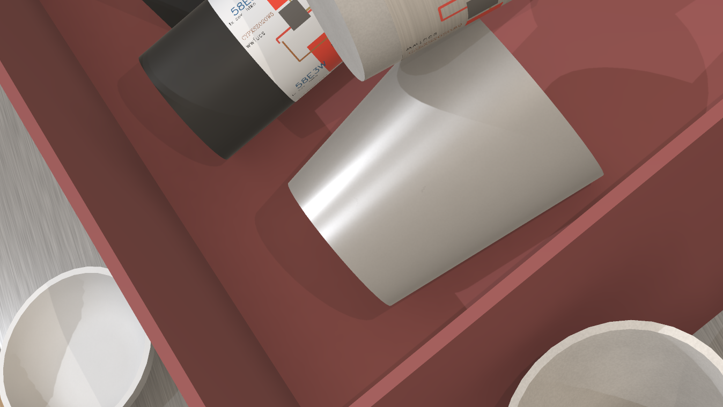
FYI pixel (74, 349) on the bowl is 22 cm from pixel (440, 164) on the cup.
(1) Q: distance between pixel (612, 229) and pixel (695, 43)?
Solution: 16.3 cm
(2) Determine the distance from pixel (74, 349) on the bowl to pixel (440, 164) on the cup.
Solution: According to the information above, 22 cm.
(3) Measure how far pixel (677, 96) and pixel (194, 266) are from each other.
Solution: 21.2 cm
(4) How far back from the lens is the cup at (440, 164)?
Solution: 51.8 cm from the camera.
